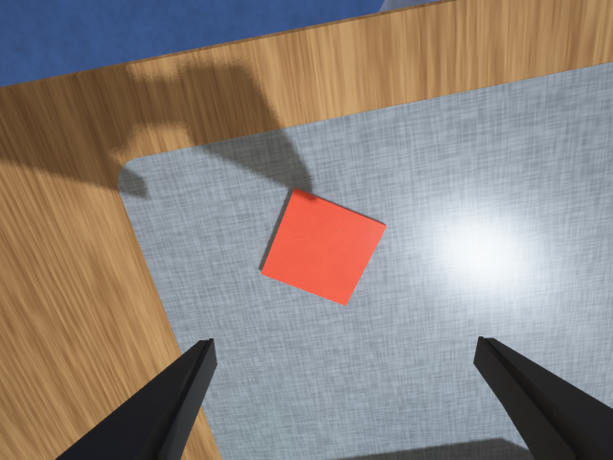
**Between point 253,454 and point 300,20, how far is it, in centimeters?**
100.1

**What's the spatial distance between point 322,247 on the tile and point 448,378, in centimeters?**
13.2

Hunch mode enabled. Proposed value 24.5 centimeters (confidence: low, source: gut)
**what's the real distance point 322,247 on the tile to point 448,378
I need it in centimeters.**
13.2

